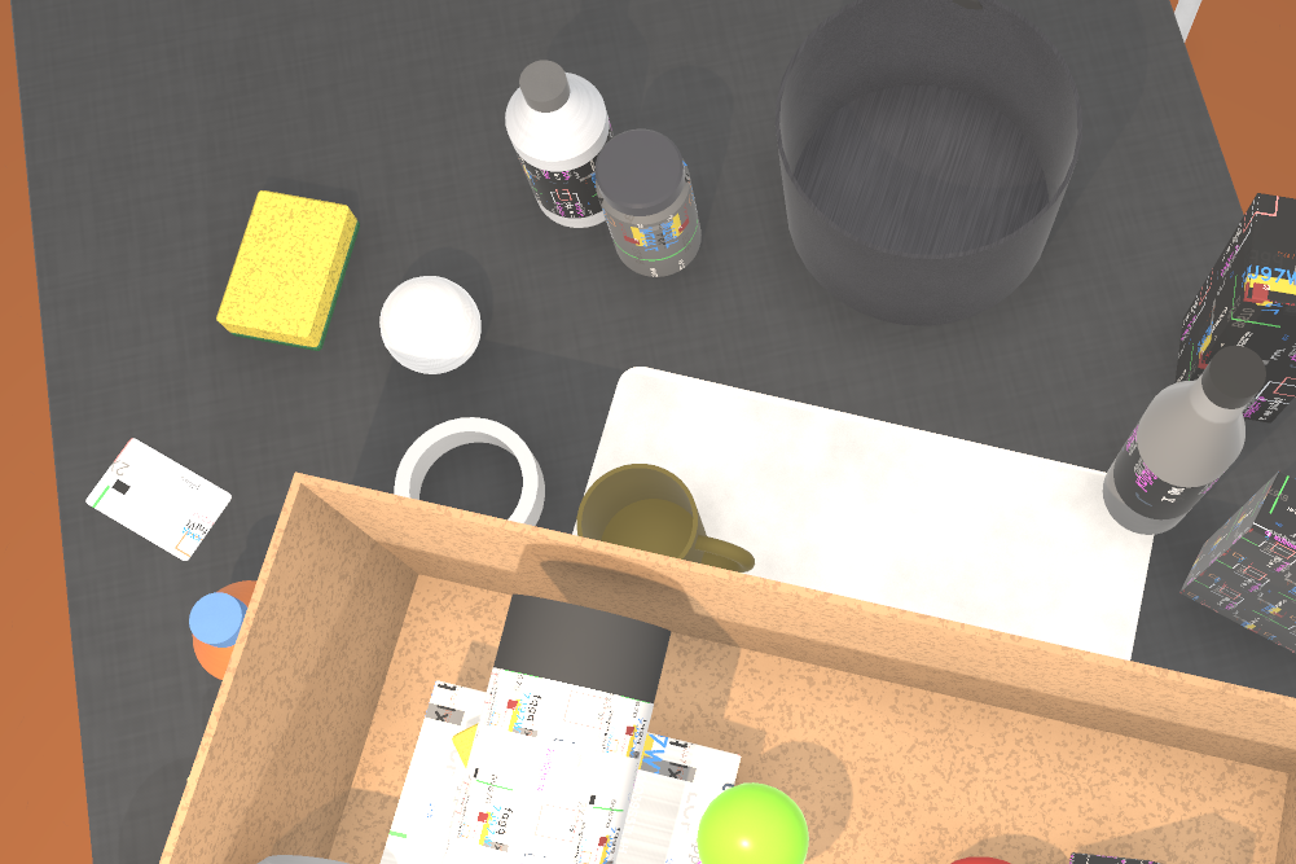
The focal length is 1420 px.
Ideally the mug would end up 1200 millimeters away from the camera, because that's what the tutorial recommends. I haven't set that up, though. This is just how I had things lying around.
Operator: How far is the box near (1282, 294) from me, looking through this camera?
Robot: about 810 millimeters
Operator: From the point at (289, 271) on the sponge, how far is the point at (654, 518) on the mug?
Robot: about 310 millimeters
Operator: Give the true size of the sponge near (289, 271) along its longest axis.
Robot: about 107 millimeters
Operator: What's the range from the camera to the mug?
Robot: about 963 millimeters
